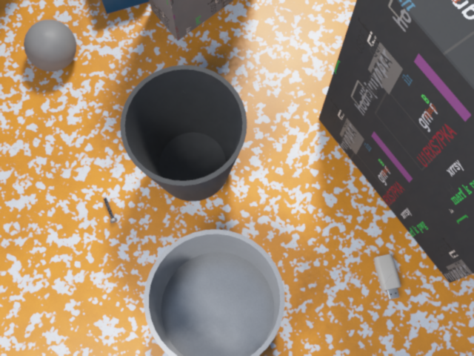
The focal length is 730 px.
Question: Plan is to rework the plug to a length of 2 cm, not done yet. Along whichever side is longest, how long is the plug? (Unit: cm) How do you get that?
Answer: Depth ≈ 53.3 cm
Endpoints: (382, 256), (394, 298)
Apparent size = √((394 − 382)² + (298 − 256)²) = 44 px
Real size = depth × apparent size / focal length = 53.3 × 44 / 730 = 3.2 cm
